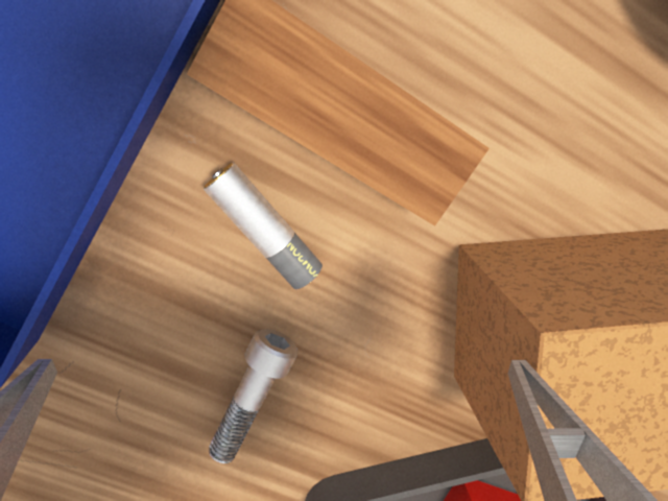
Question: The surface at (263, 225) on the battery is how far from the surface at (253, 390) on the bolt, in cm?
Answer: 6.7 cm

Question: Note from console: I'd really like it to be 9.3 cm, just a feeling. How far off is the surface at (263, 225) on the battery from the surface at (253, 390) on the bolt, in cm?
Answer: 6.7 cm

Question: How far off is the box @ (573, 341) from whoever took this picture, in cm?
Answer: 15.4 cm

